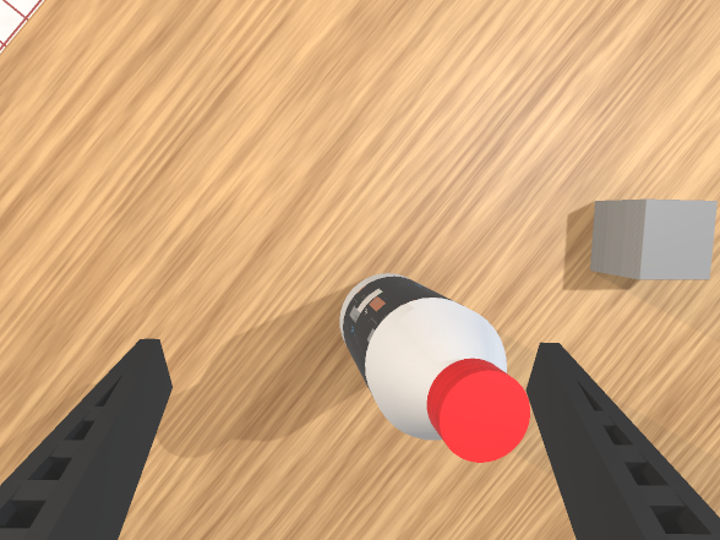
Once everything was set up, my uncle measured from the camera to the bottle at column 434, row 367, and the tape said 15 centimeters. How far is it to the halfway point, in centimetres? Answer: Going by the figure you gave, it's 7.5 centimeters.
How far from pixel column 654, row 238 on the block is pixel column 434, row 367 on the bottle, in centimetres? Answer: Straight line: 15.2 centimeters.
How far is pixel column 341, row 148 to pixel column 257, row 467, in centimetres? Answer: It comes to 16.9 centimeters.
